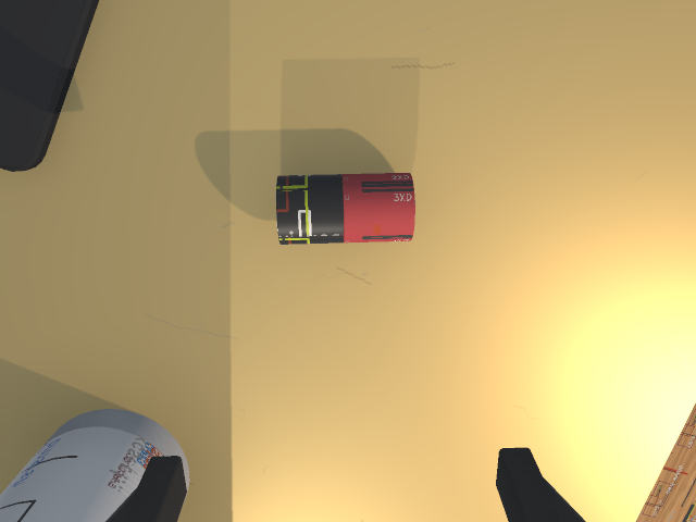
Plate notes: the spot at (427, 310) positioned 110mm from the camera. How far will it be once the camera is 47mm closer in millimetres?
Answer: 63mm
